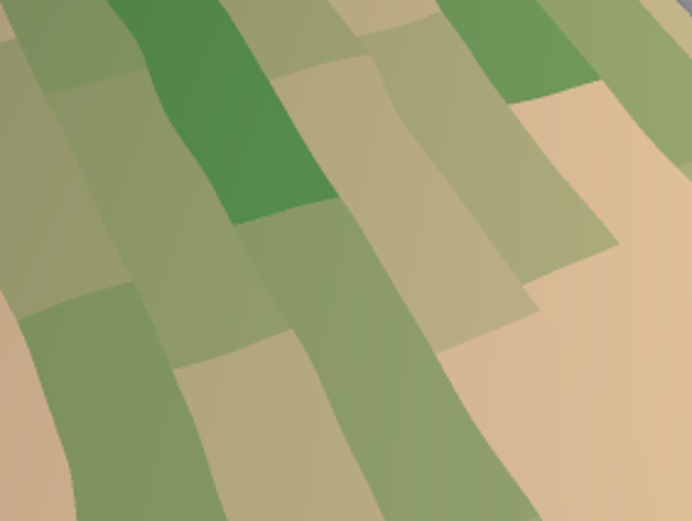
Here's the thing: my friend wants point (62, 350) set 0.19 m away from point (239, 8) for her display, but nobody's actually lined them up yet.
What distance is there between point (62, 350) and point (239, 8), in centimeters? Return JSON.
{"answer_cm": 13.2}

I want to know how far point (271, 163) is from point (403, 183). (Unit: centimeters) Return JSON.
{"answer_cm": 3.8}

